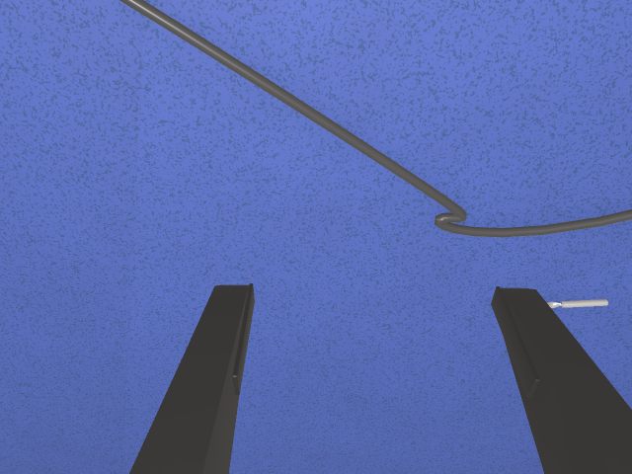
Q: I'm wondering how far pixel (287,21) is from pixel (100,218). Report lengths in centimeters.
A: 17.1 centimeters
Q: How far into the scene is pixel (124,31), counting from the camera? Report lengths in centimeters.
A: 23.3 centimeters
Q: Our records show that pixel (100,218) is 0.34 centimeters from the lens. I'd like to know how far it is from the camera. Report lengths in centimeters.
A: About 30.4 centimeters, going by the photo. Is 0.34 centimeters a typo?
